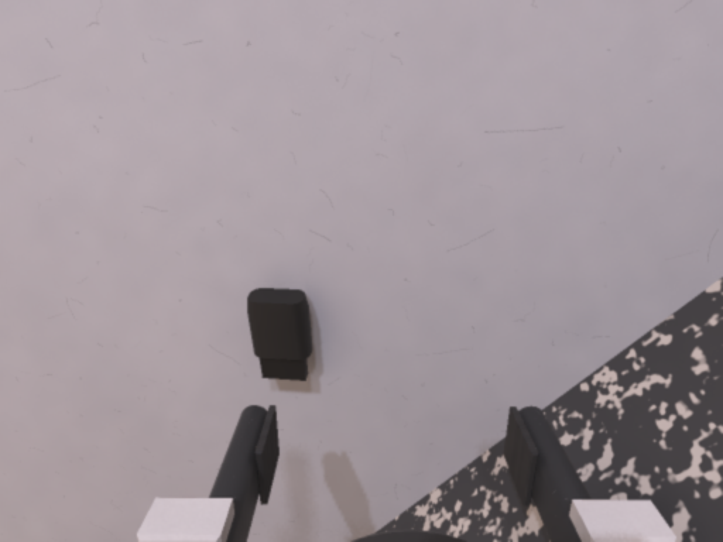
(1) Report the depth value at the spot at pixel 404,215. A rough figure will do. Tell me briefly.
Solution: I'd say 0.17 m.
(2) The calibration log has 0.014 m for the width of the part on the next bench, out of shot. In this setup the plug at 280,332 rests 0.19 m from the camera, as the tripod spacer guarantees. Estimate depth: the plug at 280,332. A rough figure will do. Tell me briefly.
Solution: 0.19 m from the camera.
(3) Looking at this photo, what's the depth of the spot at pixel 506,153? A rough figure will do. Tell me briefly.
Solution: That's 0.16 m.
